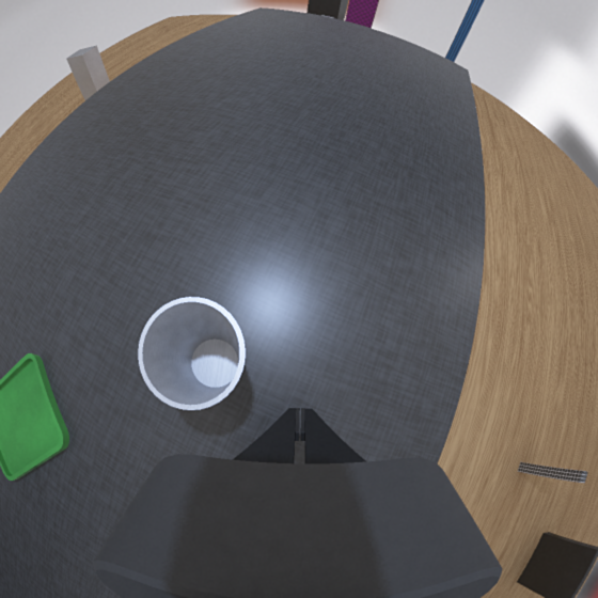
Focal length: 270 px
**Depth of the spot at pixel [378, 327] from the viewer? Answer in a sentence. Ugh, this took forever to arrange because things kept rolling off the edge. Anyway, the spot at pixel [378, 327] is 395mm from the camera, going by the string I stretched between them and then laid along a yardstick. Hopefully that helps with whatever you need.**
The spot at pixel [378, 327] sits 395mm from the camera.

